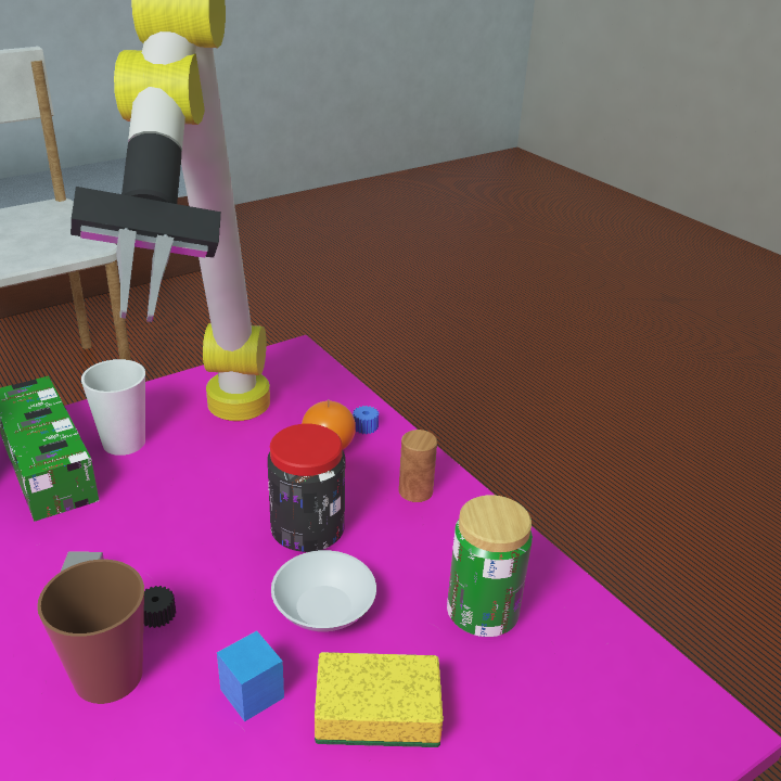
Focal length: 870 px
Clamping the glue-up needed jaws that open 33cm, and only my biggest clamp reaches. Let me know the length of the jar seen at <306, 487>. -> 13.9cm.
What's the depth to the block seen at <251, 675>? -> 76.1cm.
